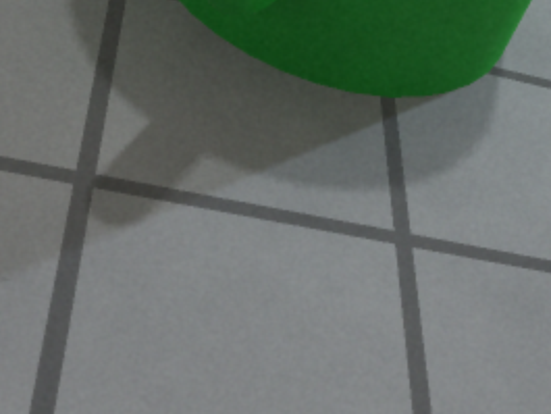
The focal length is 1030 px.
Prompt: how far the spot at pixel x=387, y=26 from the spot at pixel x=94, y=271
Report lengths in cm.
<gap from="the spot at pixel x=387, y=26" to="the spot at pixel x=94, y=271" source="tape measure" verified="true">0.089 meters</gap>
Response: 8.9 centimetres

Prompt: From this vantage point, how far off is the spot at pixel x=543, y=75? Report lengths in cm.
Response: Approx. 27.4 centimetres

